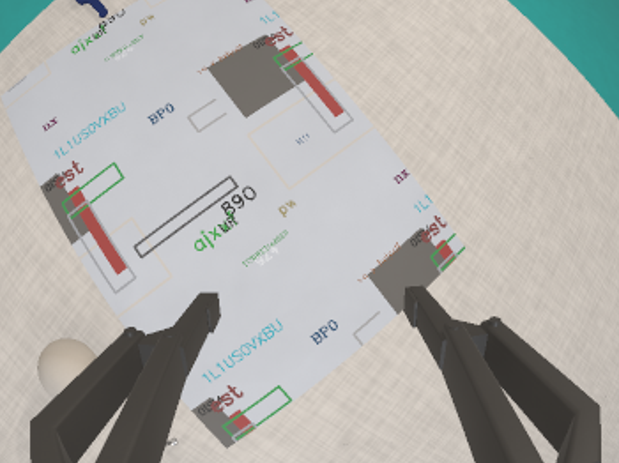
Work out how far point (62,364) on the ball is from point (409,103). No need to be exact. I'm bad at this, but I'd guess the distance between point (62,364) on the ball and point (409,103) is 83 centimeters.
The distance is about 28 centimeters.
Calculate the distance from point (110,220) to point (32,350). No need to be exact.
It's about 11 centimeters.
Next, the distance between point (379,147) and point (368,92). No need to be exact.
My estimate is 4 centimeters.
